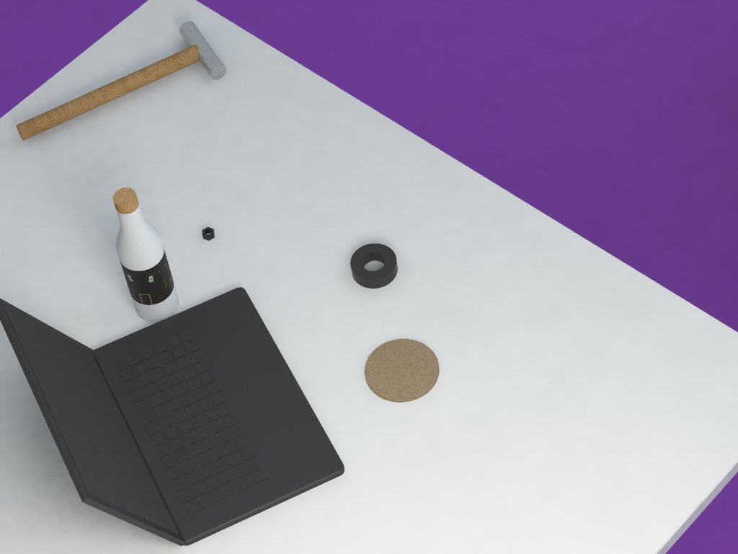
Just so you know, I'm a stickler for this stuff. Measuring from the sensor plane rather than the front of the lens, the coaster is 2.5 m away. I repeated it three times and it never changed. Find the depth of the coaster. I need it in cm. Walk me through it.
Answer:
Depth = 250.0 cm (your figure)
No estimate is needed, so the answer is 250.0 cm.
